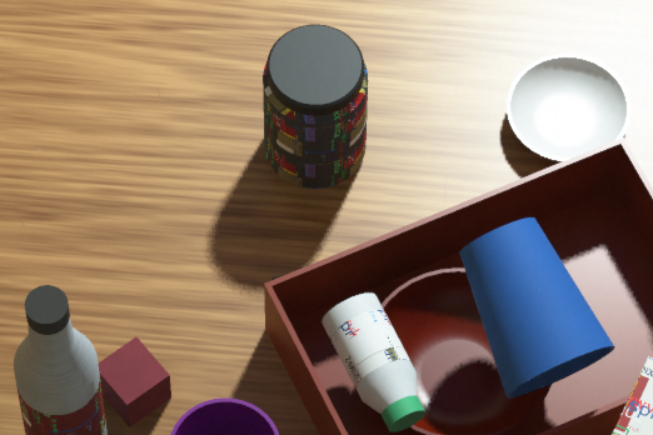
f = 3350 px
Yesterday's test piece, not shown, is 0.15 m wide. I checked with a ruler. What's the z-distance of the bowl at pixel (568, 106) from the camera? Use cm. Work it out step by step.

Real span ≈ 9.5 cm
Opposite edges: (511, 126), (621, 81)
Apparent span = √((621 - 511)² + (126 - 81)²) = 119 px
Distance = focal length × real span / apparent span = 3350 × 9.5 / 119 = 267.4 cm
